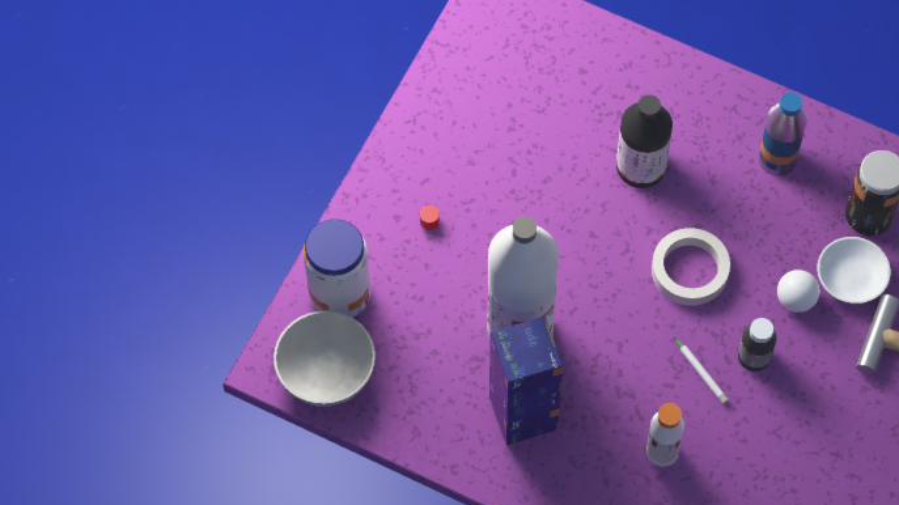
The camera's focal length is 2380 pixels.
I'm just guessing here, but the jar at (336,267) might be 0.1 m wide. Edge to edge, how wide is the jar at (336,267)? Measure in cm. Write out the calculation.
Depth ≈ 307.5 cm
Edge pixels: (306, 271), (367, 265)
Apparent size = sqrt((367 - 306)^2 + (271 - 265)^2) = 61 px
Real size = depth * apparent size / focal length = 307.5 * 61 / 2380 = 7.9 cm
